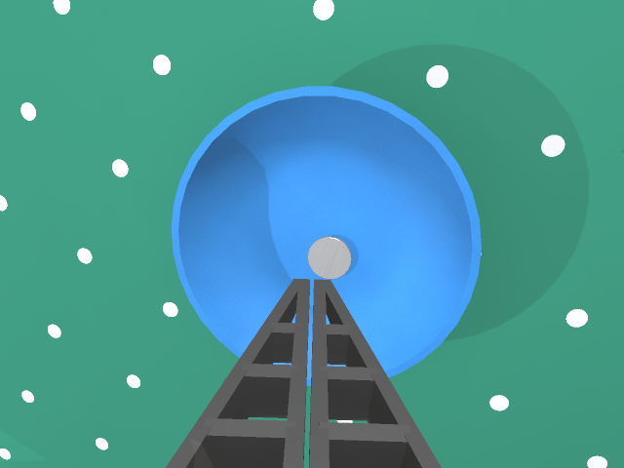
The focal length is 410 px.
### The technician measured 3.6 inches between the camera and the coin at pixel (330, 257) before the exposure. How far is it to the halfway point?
1.8 inches

